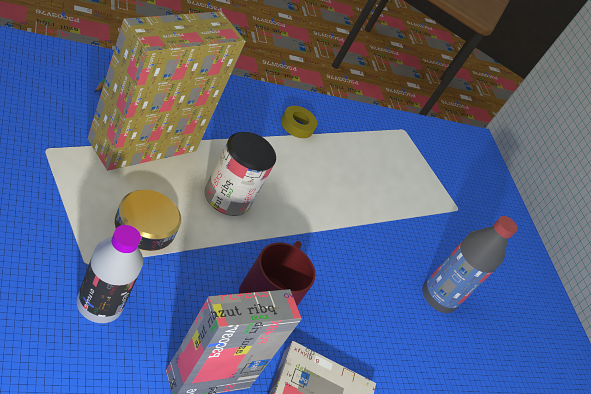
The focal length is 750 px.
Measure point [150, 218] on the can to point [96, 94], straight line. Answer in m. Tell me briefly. Close to 0.276 m.
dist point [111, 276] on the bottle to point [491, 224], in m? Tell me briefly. Estimated: 0.761 m.
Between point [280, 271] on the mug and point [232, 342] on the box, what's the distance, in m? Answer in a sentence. I get 0.249 m.
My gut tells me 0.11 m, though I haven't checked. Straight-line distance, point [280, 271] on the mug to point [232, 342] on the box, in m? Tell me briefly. Looks like 0.249 m.
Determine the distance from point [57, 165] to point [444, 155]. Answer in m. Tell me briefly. Around 0.737 m.
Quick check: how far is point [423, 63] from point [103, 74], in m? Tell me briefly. Around 2.16 m, point to point.
